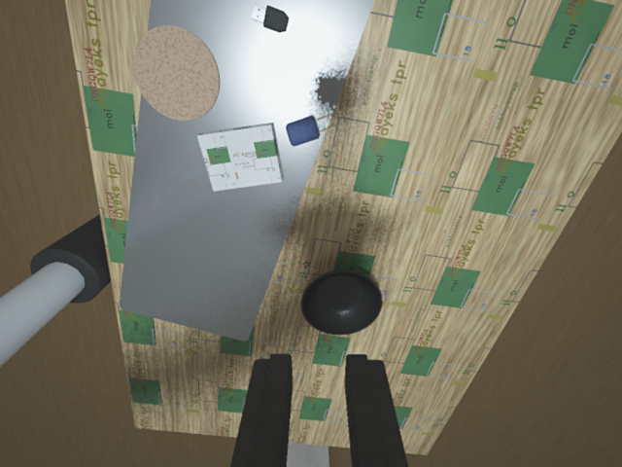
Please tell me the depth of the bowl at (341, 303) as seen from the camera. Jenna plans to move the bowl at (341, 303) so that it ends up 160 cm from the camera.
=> That's 45 cm.
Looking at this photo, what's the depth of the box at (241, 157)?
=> About 33 cm from the camera.
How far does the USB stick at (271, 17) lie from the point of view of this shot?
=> 29 cm or so.
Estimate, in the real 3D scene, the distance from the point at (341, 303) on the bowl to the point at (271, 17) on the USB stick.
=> Somewhere around 36 cm.
